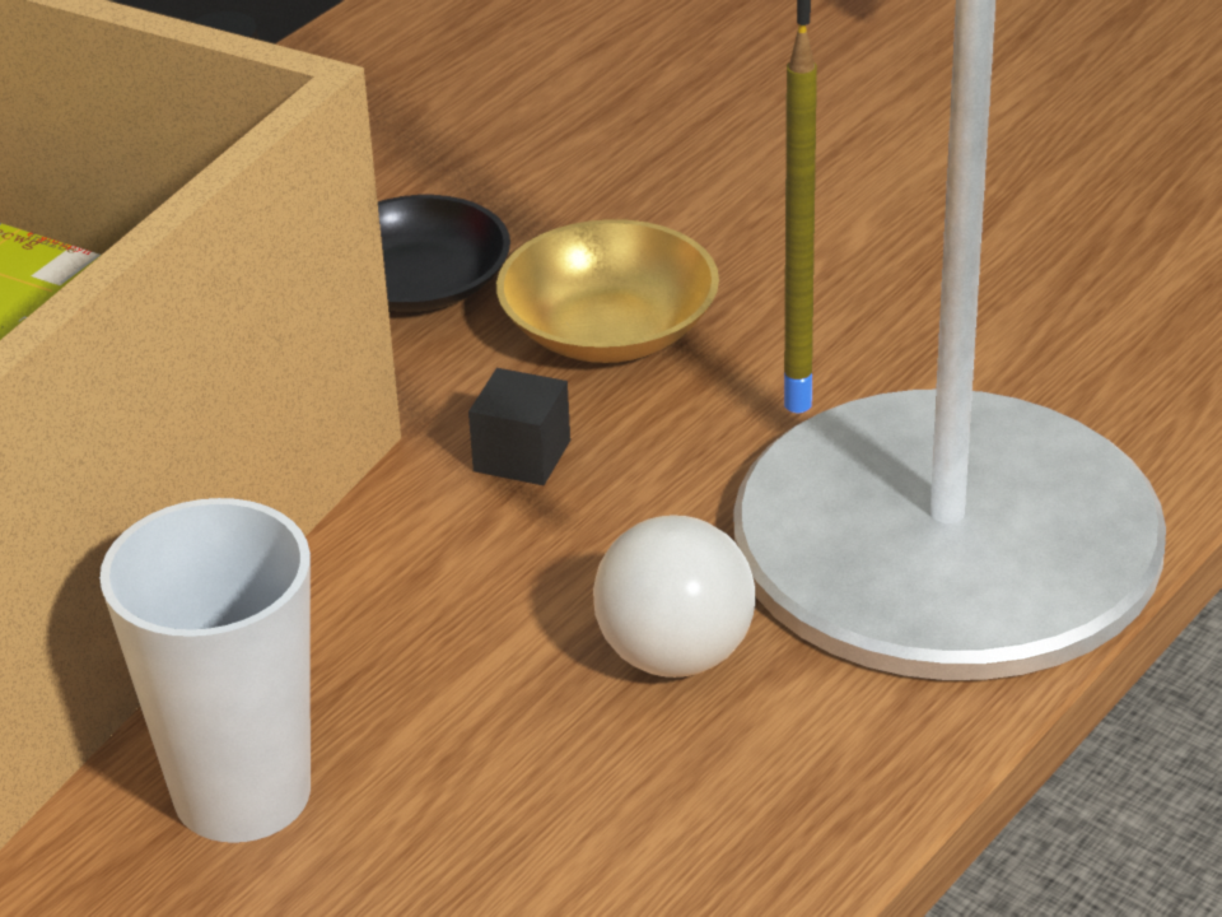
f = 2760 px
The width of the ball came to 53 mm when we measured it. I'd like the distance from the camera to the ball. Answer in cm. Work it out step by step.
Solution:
Actual size = 5.3 cm (from the question)
Edges: (593, 596), (754, 596)
Size in pixels = 754 - 593 = 161 px
Distance from the camera = focal length · actual size / size in pixels = 2760 · 5.3 / 161 = 90.9 cm
